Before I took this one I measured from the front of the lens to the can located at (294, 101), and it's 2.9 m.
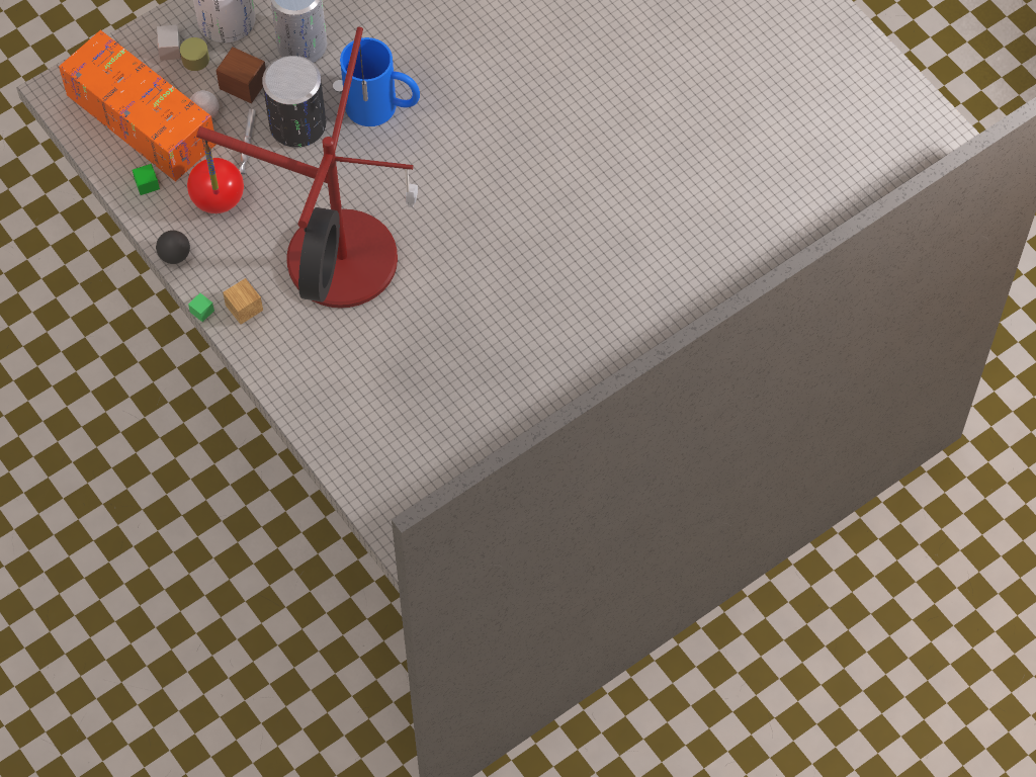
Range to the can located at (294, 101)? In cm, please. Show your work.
Depth = 290.0 cm (given)
So the depth is 290.0 cm.
